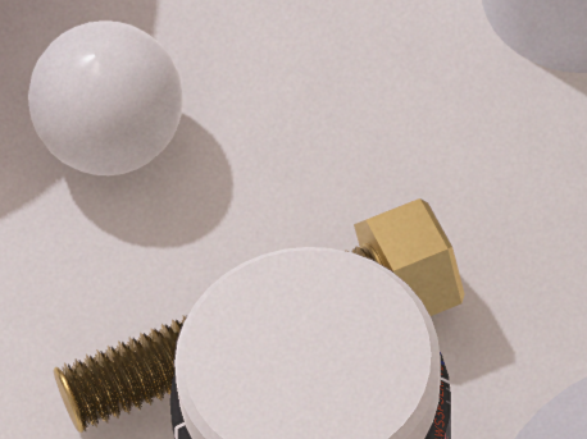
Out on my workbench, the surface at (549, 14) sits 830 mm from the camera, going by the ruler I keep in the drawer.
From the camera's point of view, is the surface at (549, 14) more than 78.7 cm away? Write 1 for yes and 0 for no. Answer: 1
